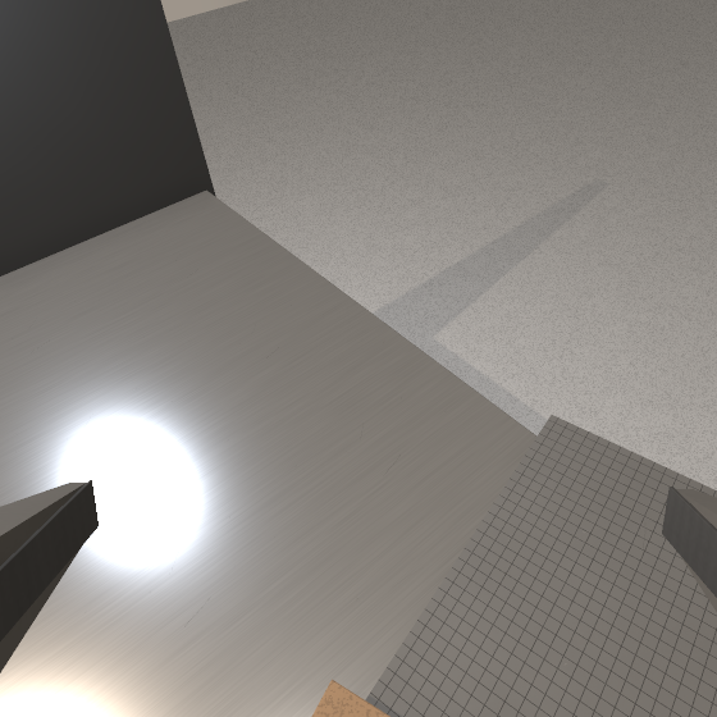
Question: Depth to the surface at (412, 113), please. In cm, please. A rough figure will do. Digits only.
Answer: 270

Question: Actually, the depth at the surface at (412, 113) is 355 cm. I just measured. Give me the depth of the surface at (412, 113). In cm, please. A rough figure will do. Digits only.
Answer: 355

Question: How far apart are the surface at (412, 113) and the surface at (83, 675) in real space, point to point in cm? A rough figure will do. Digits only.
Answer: 361

